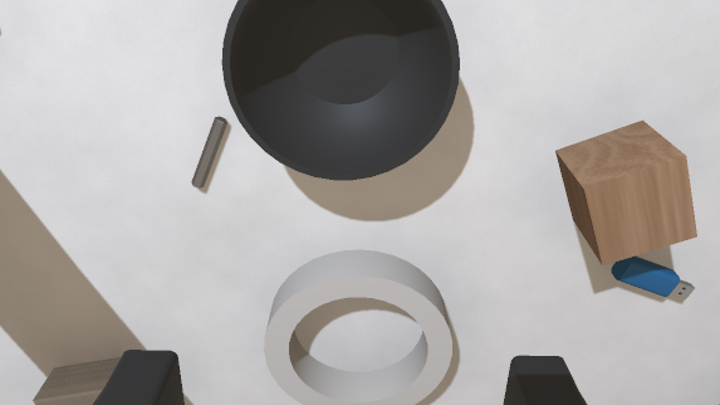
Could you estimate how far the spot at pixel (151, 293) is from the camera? 323 mm or so.
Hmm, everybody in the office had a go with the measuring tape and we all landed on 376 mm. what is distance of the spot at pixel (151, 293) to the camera That's 376 mm.
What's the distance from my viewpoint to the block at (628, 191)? The depth is 283 mm.
